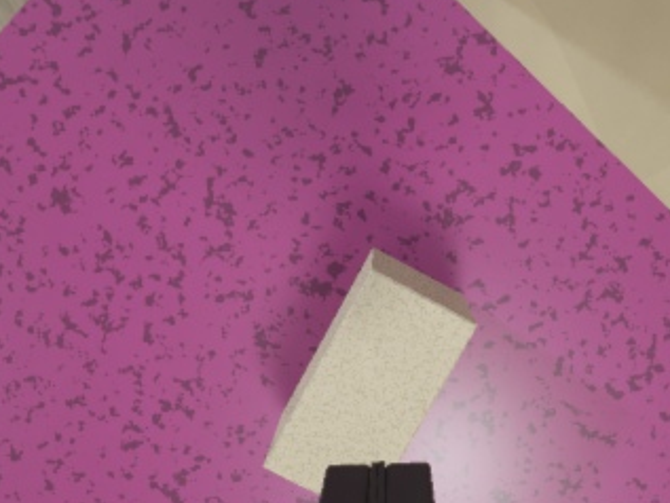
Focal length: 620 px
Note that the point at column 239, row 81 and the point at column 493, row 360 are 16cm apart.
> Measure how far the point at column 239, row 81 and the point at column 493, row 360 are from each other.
16cm
